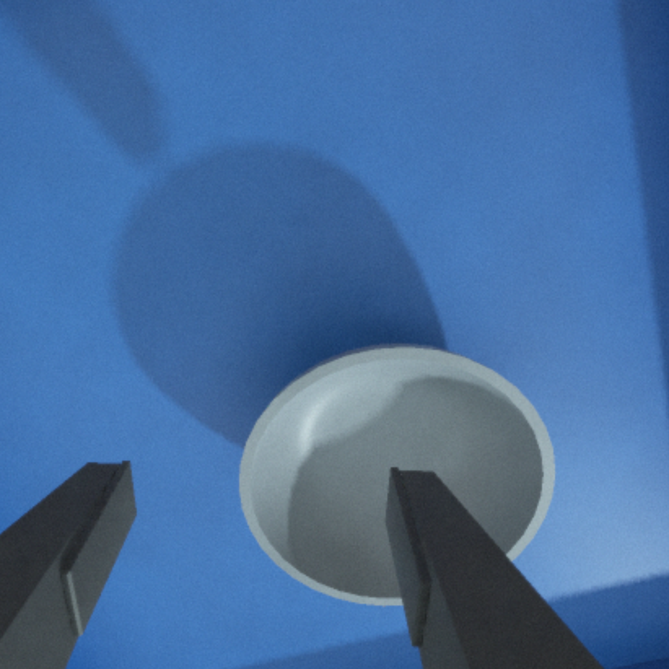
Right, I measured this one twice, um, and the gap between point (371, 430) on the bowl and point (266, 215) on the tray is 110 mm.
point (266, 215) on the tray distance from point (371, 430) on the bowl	110 mm
